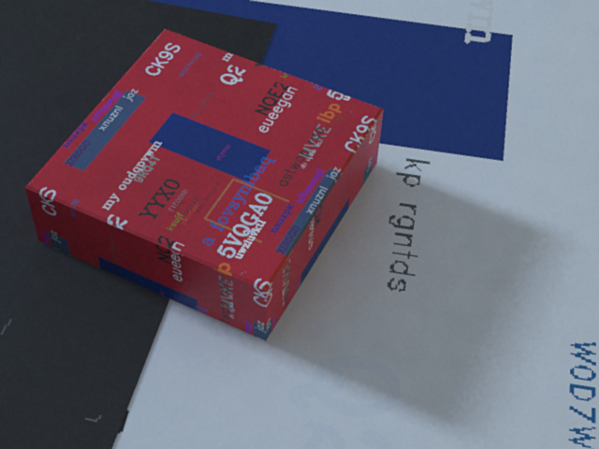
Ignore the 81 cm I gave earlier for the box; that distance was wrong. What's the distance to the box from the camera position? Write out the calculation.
Real size ~ 8.6 cm
Edges: (85, 119), (334, 229)
Apparent size = sqrt((334 - 85)**2 + (229 - 119)**2) = 272 px
Focal length ~ 1110 px
Depth = focal length * real size / apparent size = 1110 * 8.6 / 272 = 35.1 cm
